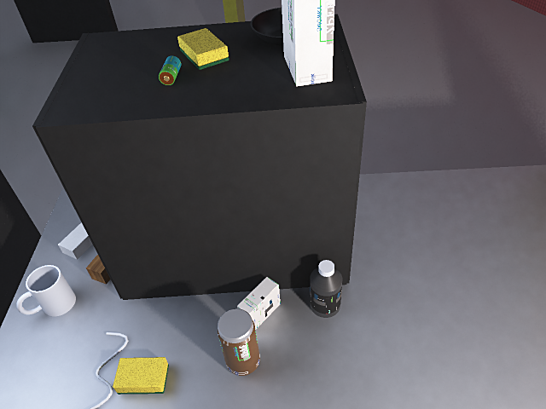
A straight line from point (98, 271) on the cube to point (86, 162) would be 37 centimeters long.
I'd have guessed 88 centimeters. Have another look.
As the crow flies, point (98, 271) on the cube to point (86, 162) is 37 centimeters.
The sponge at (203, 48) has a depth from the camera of 79 centimeters.
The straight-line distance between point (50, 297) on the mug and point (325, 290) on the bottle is 56 centimeters.
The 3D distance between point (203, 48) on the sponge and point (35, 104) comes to 237 centimeters.
